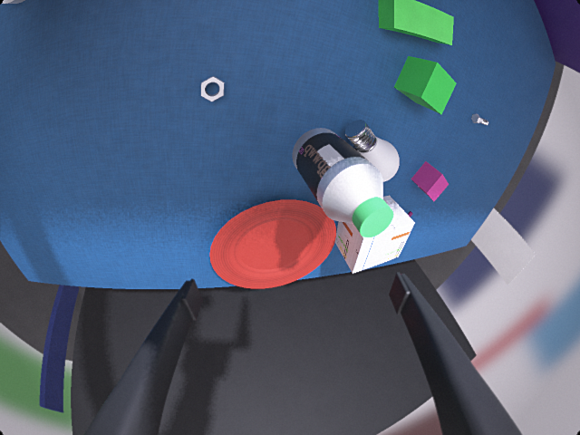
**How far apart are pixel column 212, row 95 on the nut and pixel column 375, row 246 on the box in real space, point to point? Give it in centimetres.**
26.1 cm

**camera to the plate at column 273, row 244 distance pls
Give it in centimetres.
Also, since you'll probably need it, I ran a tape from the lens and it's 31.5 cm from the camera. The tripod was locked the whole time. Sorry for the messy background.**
31.5 cm

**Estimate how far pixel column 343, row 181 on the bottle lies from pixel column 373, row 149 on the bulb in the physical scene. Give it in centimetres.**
8.1 cm

